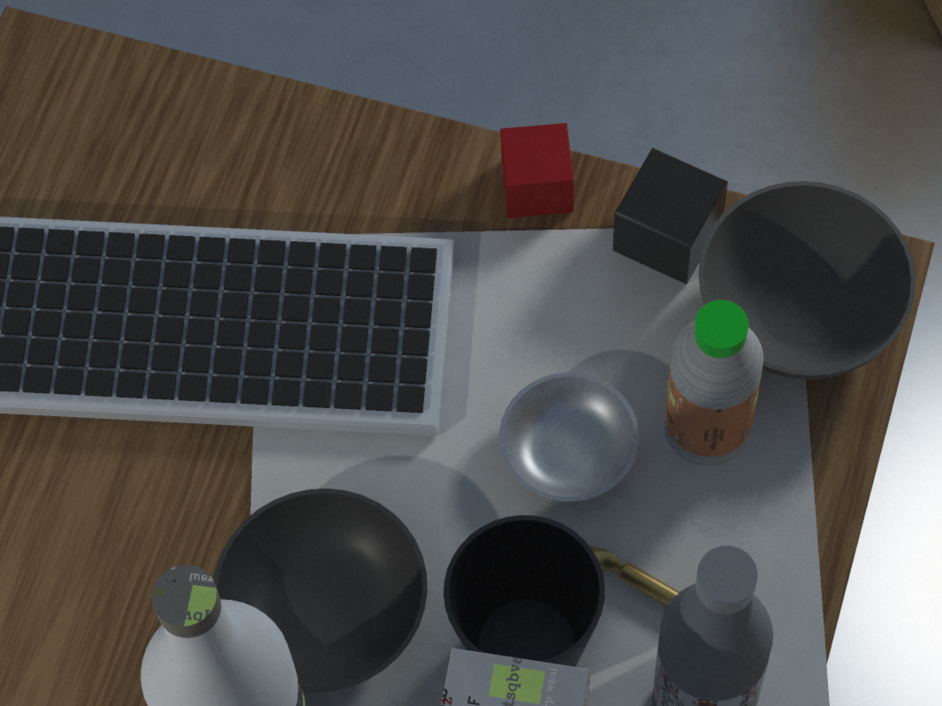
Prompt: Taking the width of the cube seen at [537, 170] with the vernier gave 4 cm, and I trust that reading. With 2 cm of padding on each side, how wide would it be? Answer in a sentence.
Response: Going by the figure you gave, it's 8 cm.

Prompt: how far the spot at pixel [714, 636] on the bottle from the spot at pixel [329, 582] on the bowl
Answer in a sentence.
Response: I get 27 cm.

